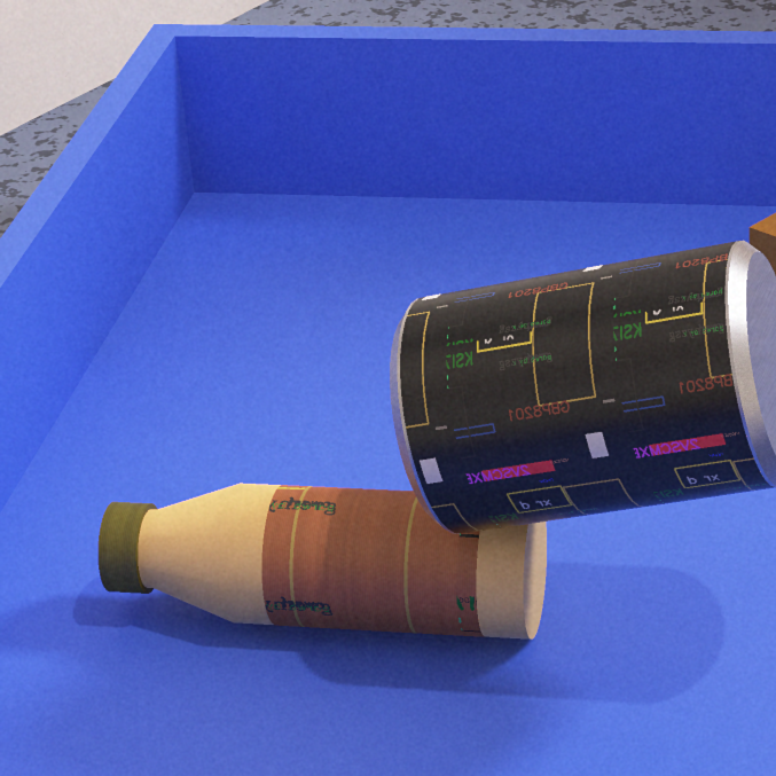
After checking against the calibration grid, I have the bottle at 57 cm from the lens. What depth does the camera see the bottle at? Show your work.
Distance from the camera ≈ 57.0 cm (your figure)
Answer: 57.0 cm
